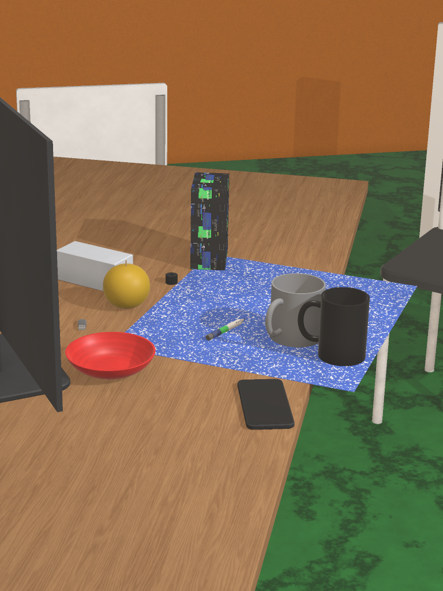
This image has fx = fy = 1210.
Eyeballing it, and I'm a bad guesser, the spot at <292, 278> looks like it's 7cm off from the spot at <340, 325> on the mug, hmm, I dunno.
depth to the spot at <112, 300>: 211cm.
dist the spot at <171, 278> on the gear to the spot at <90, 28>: 326cm.
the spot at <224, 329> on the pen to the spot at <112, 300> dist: 21cm.
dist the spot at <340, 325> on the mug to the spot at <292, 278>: 17cm.
